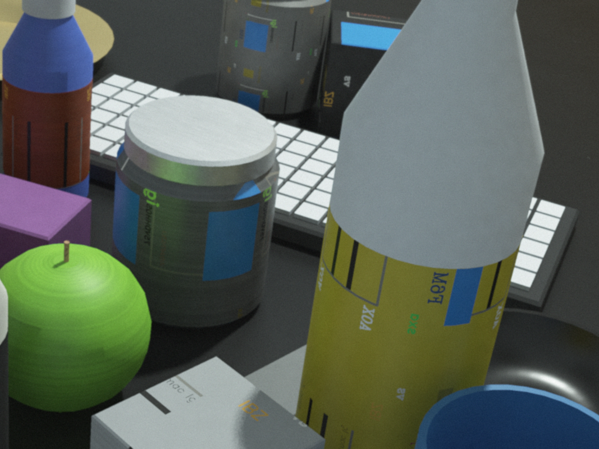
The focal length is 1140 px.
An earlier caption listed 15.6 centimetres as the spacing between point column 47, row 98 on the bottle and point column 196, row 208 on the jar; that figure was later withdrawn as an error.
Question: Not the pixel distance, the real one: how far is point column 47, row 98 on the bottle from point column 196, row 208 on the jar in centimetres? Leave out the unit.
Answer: 14.7

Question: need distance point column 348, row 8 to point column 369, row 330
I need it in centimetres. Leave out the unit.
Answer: 69.4

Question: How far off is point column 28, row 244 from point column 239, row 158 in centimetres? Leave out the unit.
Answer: 13.2

